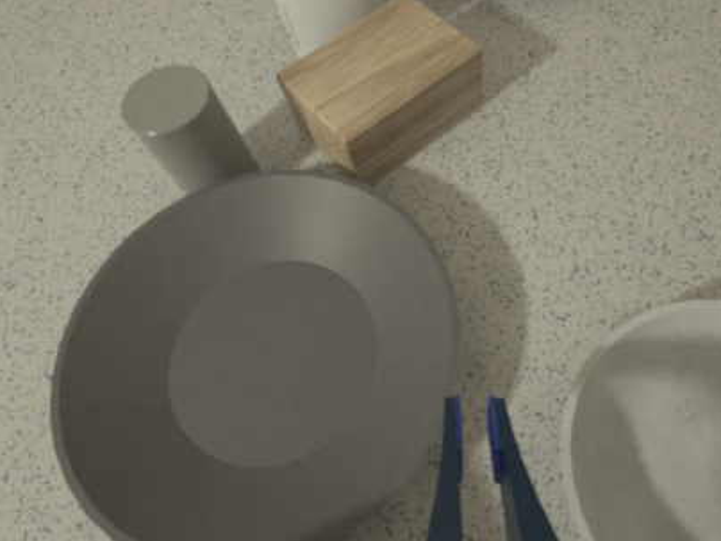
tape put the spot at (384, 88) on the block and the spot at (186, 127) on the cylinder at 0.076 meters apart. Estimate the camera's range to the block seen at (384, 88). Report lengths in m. about 0.226 meters
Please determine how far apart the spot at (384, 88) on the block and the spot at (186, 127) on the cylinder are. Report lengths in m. 0.076 meters
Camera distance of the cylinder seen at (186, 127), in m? about 0.212 meters
